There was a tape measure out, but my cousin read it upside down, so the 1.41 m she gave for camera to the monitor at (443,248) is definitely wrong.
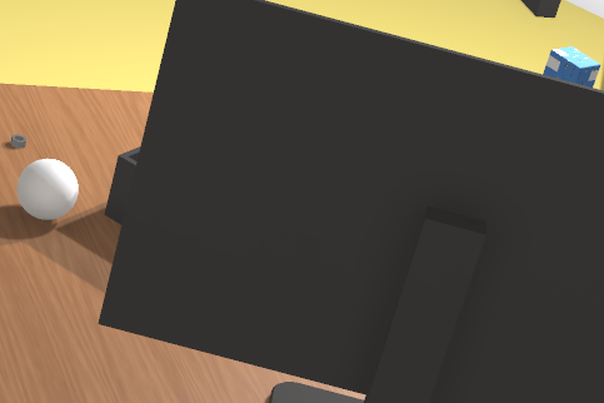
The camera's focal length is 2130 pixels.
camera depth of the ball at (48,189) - 2.23 m
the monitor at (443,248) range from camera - 1.88 m
